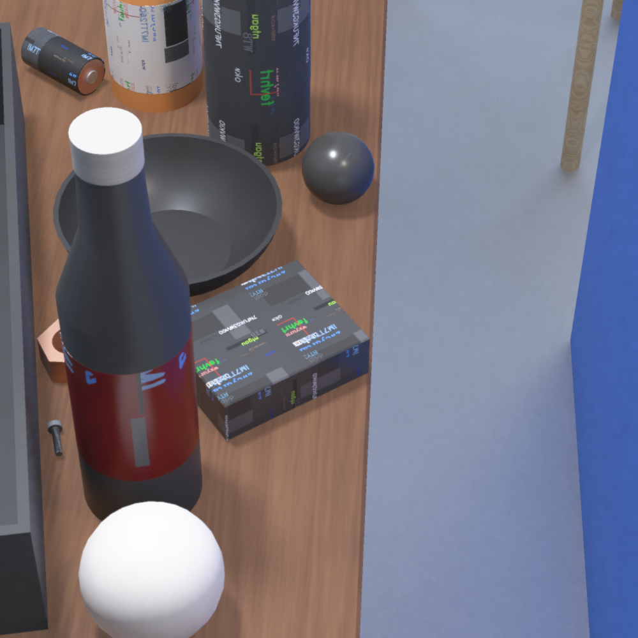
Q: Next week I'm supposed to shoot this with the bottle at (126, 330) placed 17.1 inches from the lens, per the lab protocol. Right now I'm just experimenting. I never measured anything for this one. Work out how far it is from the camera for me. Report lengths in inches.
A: 30
